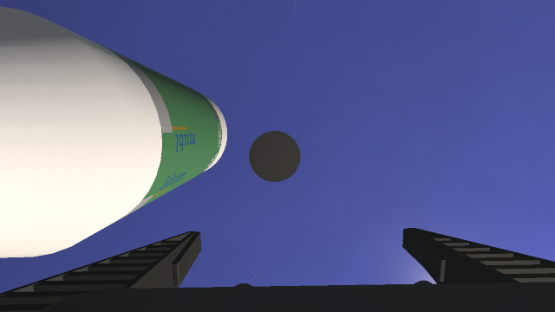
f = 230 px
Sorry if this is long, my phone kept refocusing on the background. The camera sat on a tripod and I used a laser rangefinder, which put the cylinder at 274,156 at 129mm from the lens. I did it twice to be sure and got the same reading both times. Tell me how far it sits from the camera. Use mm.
129mm
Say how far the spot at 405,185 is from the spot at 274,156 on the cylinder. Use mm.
97mm
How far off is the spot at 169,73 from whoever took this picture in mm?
150mm
